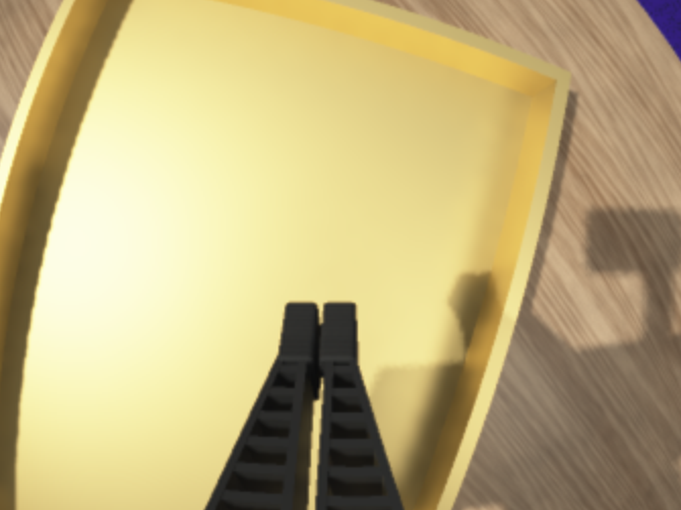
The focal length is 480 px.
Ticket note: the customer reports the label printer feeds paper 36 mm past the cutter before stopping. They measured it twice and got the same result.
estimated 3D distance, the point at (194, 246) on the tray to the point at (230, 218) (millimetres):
19
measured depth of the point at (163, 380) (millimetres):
184
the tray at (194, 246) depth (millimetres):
184
